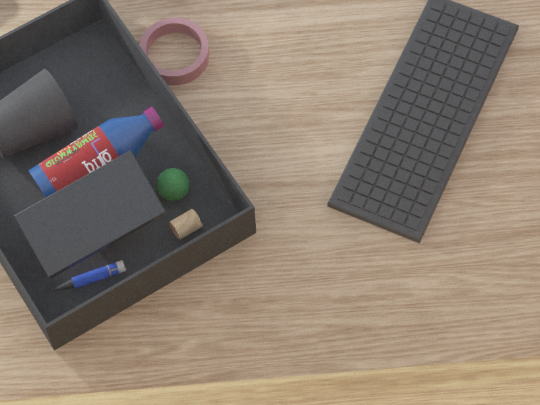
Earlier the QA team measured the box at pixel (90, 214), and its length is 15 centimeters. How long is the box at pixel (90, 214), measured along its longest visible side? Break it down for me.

Actual size: about 15.0 cm (as stated)
There's nothing to calculate: the length is 15.0 cm.
